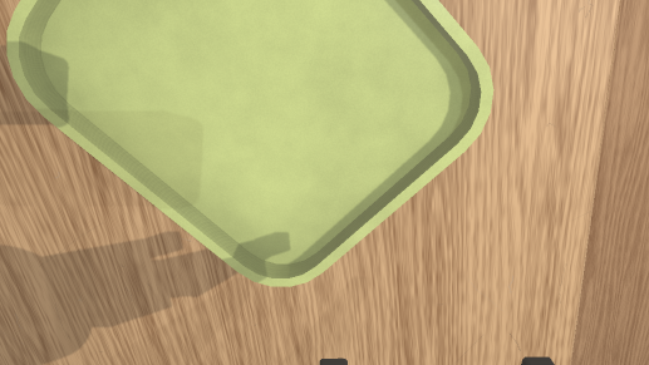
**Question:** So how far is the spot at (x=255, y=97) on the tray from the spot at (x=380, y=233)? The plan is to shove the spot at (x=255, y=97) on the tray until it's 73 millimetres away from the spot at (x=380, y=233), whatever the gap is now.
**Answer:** 107 millimetres

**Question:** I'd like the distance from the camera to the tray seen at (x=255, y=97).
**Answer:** 213 millimetres

